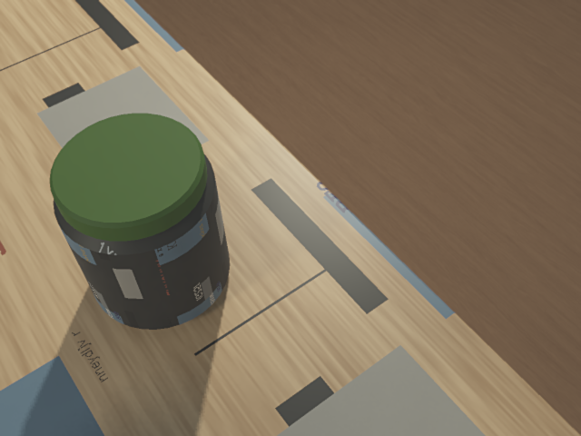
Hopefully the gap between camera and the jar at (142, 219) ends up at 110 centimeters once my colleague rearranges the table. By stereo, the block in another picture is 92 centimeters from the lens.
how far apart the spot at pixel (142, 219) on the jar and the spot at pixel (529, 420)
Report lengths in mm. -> 238
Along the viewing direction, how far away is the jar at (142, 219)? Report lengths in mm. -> 333
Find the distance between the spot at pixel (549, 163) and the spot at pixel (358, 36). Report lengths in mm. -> 693
